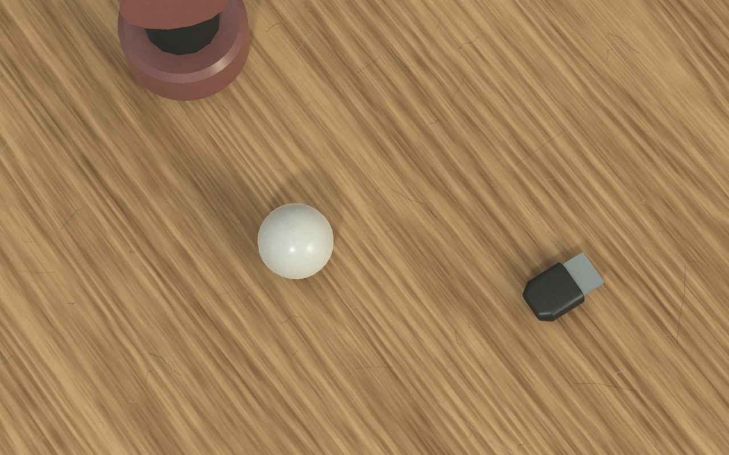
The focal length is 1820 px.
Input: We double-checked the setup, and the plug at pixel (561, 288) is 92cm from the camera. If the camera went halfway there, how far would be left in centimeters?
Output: 46cm
